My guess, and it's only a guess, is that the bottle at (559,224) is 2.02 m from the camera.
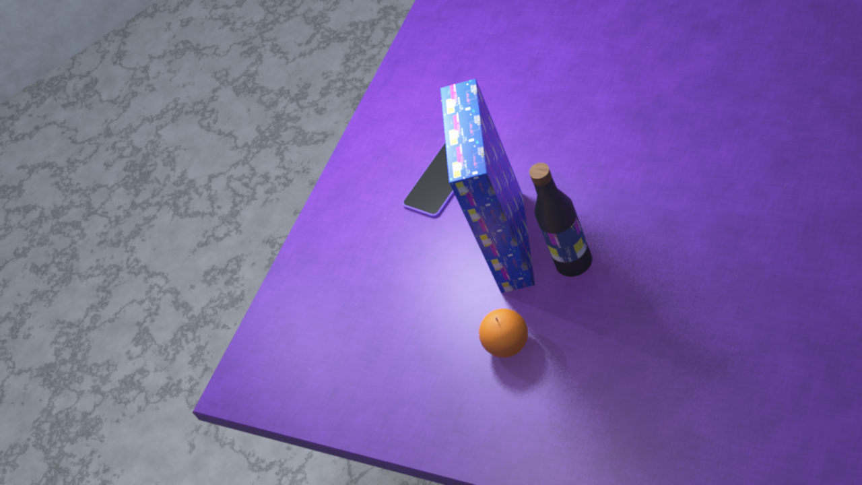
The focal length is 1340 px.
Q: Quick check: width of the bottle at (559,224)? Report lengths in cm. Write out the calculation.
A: Depth ≈ 201.7 cm
Opposite edges: (539, 226), (576, 212)
Span in pixels = √((576 − 539)² + (226 − 212)²) = 40 px
Physical span = depth × span in pixels / focal length = 201.7 × 40 / 1340 = 6.0 cm
